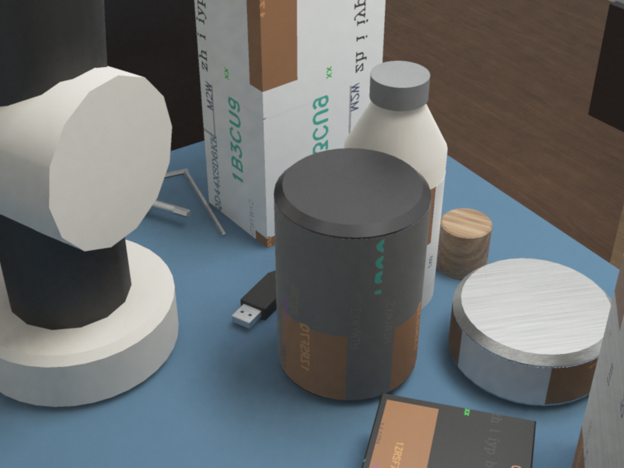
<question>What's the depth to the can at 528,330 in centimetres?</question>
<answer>~47.7 centimetres</answer>
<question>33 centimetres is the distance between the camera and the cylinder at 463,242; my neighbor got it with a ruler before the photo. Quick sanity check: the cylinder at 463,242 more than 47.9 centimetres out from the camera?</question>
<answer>no</answer>
